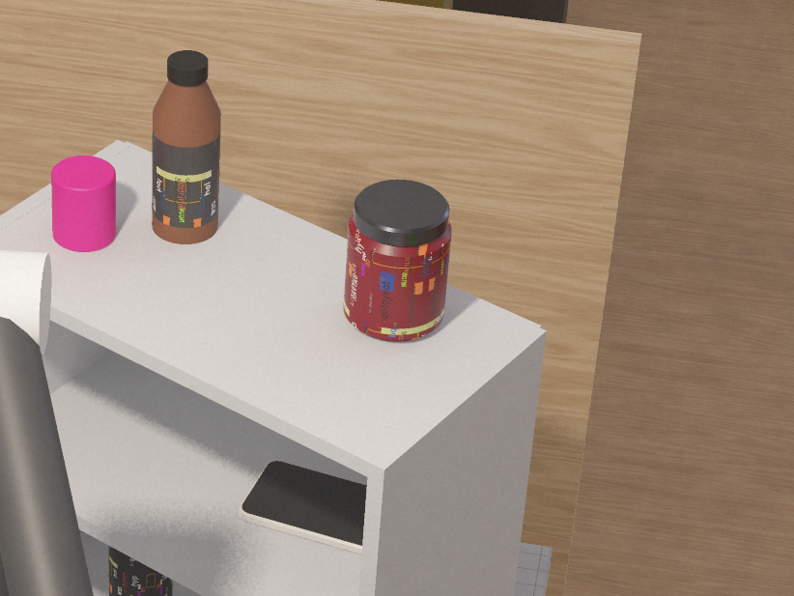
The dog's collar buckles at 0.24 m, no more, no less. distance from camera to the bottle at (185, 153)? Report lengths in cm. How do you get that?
Actual size ~ 4.9 cm
Edge pixels: (153, 146), (220, 147)
Size in the image = sqrt((220 - 153)**2 + (147 - 146)**2) = 67 px
Focal length ~ 2620 px
Depth = focal length * actual size / size in the image = 2620 * 4.9 / 67 = 191.6 cm
